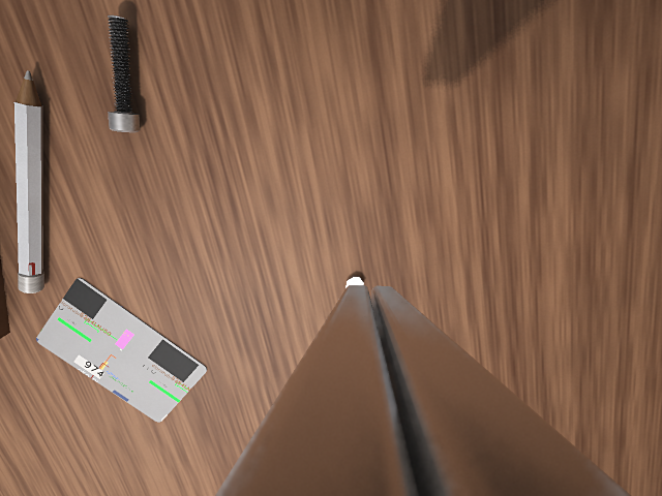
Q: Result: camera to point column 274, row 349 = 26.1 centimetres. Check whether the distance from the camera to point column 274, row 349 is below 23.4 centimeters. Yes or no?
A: no
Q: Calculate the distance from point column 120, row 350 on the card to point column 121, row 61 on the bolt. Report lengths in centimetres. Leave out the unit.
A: 18.2
